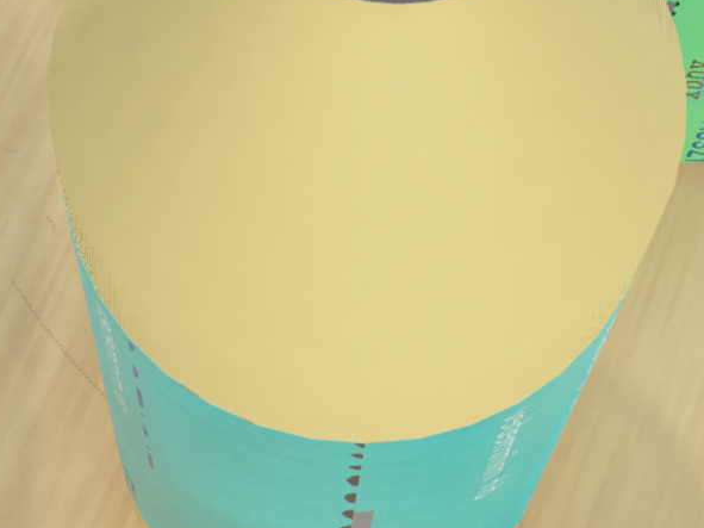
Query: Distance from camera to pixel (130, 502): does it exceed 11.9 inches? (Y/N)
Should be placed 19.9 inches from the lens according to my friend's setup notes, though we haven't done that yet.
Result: Y.
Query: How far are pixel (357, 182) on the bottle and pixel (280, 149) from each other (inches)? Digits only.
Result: 0.3
